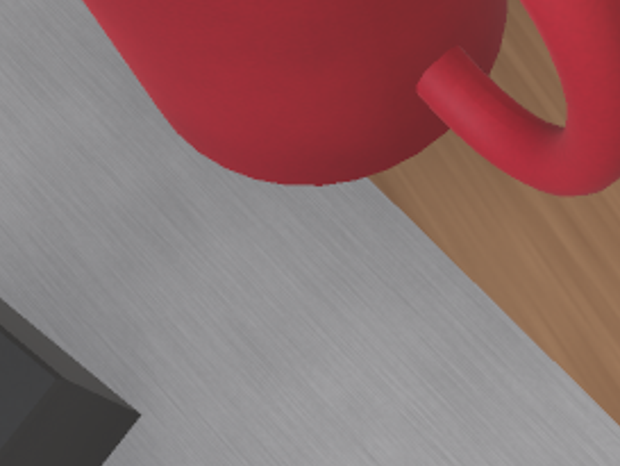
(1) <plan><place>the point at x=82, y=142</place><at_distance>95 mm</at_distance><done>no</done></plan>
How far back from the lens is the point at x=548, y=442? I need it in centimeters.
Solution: Approximately 19.8 cm
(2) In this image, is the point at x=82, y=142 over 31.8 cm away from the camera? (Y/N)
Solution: N
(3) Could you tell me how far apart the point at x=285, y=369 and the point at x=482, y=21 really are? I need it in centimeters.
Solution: Approximately 6.8 cm
